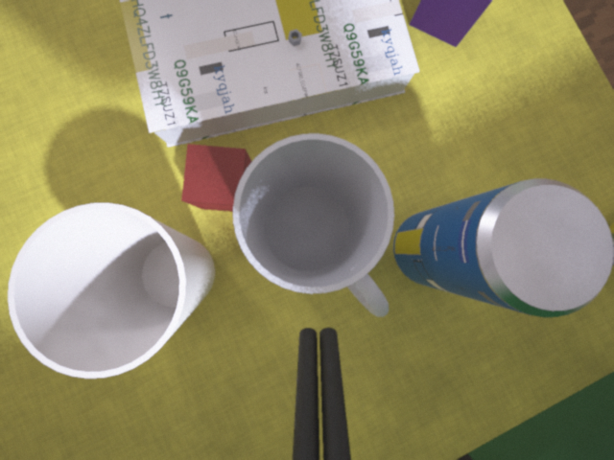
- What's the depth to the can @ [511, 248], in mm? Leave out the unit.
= 125
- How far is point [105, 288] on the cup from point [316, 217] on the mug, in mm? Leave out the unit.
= 168
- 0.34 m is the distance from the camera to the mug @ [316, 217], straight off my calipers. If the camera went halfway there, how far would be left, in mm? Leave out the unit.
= 170
